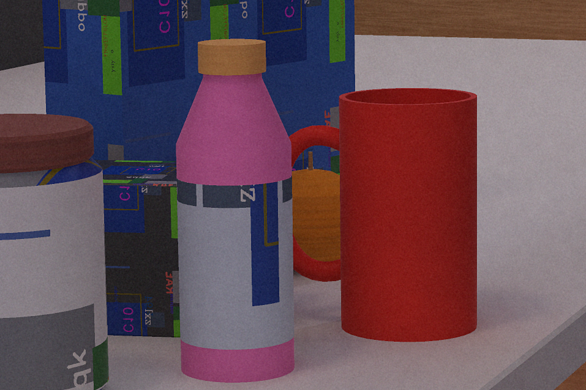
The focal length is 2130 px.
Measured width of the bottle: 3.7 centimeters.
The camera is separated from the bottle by 67.7 centimeters.
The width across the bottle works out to 3.7 centimeters.
